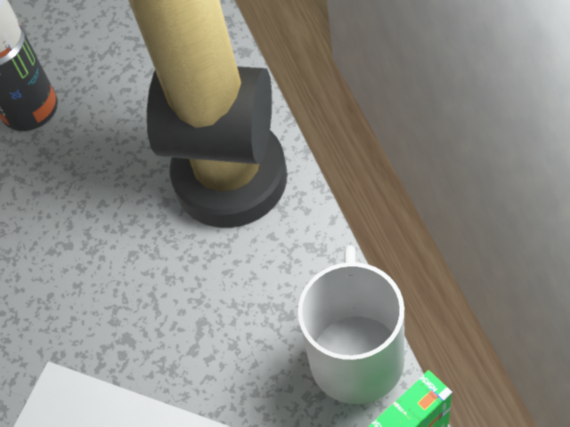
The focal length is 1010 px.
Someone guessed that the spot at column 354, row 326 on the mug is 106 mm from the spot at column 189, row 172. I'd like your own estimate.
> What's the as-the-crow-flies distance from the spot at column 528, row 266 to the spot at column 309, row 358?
Approx. 591 mm
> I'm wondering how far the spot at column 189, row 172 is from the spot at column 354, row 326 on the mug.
Approx. 231 mm
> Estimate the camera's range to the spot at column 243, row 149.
Approx. 914 mm
